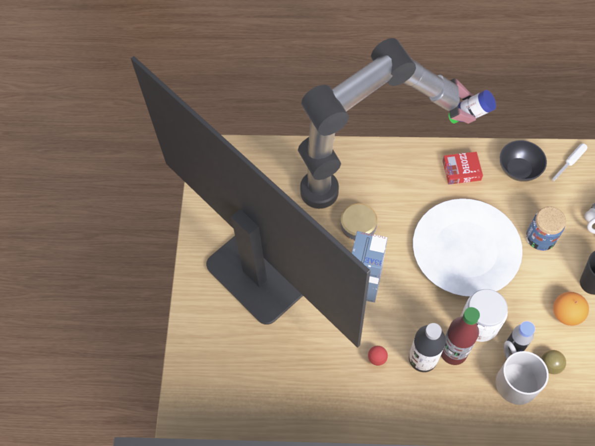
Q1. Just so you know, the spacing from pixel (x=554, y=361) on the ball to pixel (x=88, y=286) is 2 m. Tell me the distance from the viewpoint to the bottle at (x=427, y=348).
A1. 2.06 m

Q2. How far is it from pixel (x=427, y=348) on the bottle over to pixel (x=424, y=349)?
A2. 0.01 m

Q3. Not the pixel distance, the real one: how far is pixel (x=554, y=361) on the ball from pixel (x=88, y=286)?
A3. 2 m

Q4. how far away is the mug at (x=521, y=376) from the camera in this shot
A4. 2.2 m

